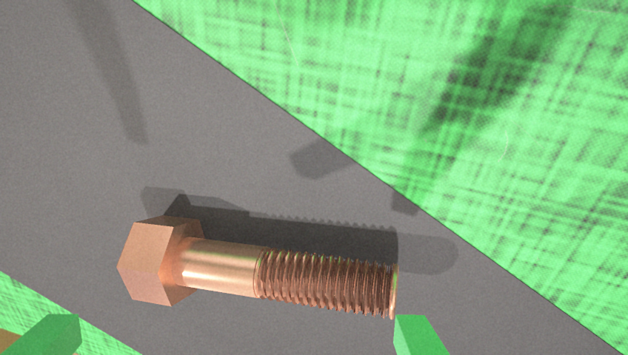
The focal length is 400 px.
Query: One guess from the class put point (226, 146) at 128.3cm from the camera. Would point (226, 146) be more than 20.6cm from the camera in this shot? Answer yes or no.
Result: no
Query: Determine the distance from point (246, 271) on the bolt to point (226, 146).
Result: approximately 4.6cm
